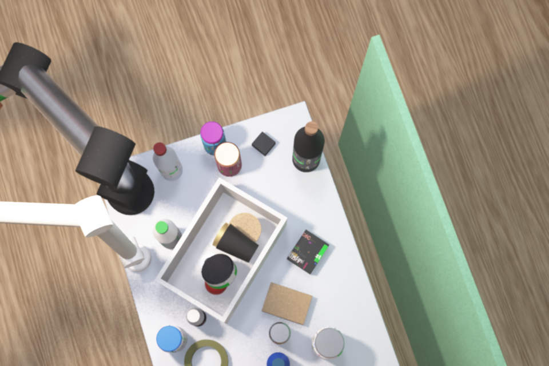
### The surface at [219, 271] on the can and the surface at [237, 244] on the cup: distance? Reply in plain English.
The 3D distance between the surface at [219, 271] on the can and the surface at [237, 244] on the cup comes to 0.08 meters.

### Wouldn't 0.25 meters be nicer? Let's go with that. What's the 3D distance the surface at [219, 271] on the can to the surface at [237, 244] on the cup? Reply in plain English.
Measured point to point, the surface at [219, 271] on the can and the surface at [237, 244] on the cup are 0.08 meters apart.

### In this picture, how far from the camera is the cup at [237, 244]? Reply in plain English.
The range from the camera to the cup at [237, 244] is 1.92 meters.

